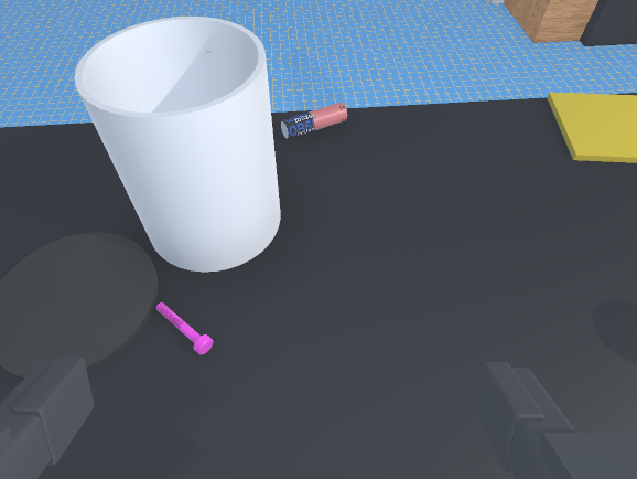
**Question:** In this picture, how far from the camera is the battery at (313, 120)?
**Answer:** 32.4 cm

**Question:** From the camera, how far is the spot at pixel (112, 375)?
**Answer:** 21.4 cm

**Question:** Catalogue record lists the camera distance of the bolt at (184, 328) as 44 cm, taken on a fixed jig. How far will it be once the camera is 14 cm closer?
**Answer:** 30 cm

